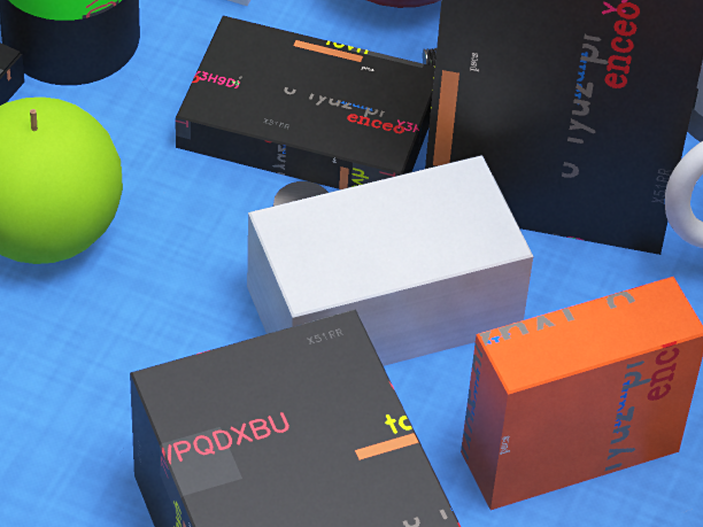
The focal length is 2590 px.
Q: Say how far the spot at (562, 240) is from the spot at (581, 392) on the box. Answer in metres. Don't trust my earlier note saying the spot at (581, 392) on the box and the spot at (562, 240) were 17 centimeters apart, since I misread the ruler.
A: 0.136 m.
